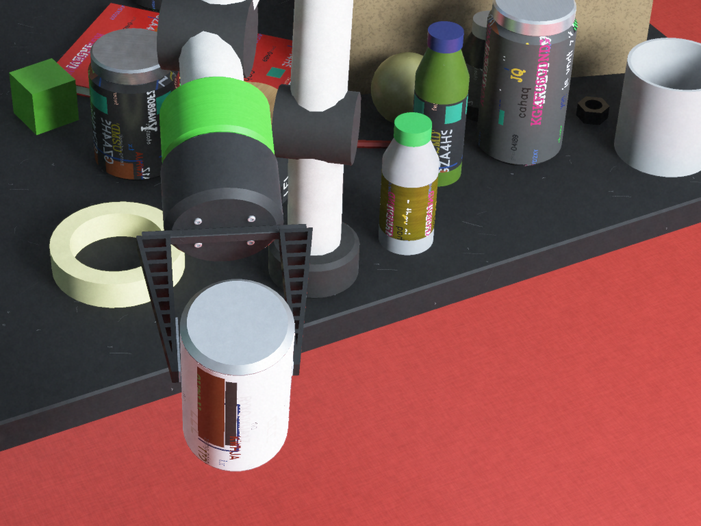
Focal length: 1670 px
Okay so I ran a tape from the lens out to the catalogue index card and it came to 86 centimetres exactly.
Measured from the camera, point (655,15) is 311 centimetres away.
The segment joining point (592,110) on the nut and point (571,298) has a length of 95 centimetres.
